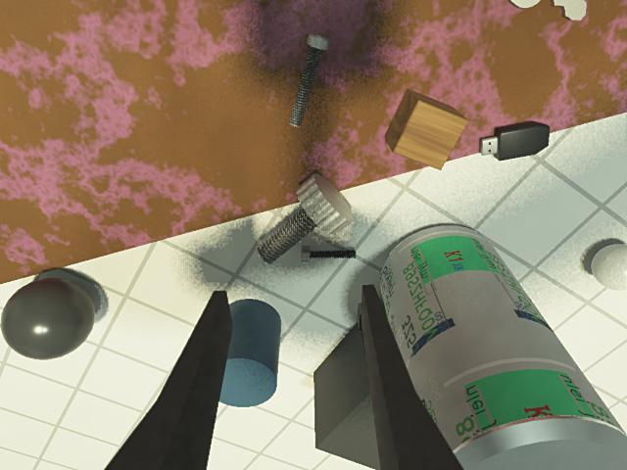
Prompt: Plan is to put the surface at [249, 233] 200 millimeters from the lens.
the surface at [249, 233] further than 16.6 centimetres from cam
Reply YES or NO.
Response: YES.

